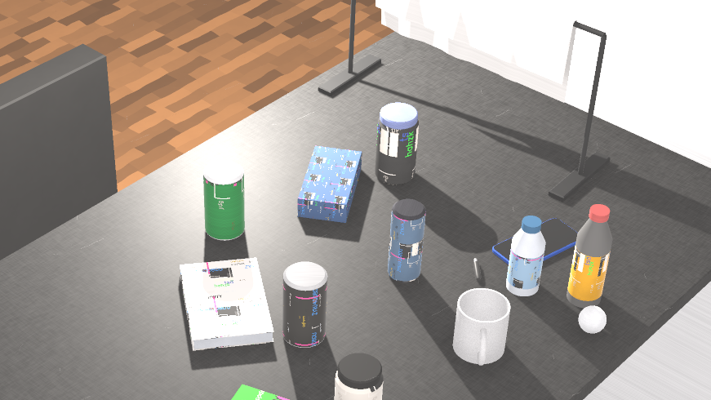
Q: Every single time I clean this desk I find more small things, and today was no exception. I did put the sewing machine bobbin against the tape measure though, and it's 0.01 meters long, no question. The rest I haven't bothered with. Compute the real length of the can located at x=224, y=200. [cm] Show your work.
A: Distance: about 234.6 cm
Opposite edges: (223, 160), (225, 240)
Apparent span = sqrt((225 - 223)^2 + (240 - 160)^2) = 80 px
Focal length: about 1440 px
True span = distance * apparent span / focal length = 234.6 * 80 / 1440 = 13.0 cm
